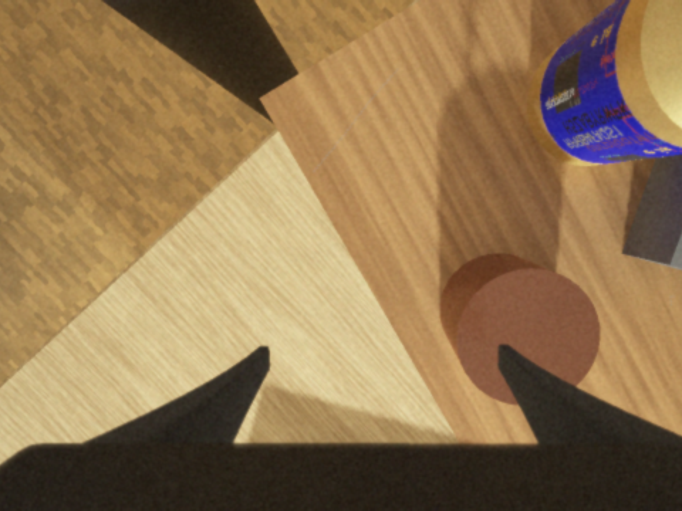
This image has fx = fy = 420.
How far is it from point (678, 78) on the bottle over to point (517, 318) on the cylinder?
8.8 cm.
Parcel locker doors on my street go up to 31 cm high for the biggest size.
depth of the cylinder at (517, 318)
15.4 cm.
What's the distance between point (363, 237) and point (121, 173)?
114.3 cm.
